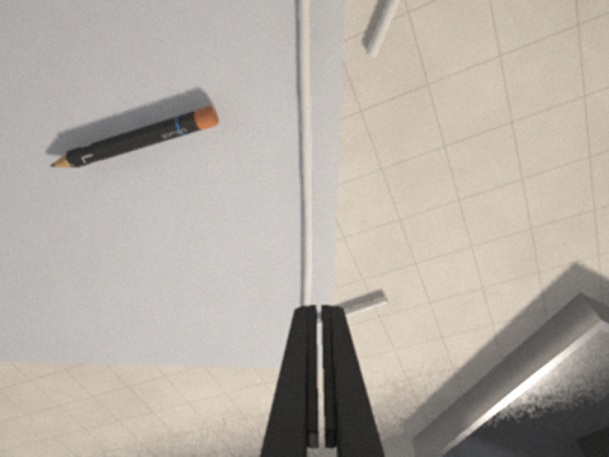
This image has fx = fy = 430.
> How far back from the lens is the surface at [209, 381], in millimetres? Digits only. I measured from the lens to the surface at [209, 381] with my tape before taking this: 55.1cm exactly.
551
